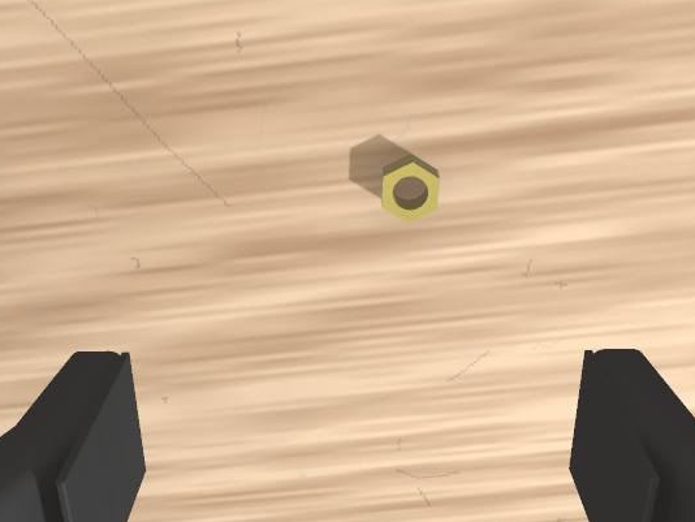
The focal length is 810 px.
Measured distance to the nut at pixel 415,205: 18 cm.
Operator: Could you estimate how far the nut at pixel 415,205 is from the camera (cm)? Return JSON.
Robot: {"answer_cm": 18}
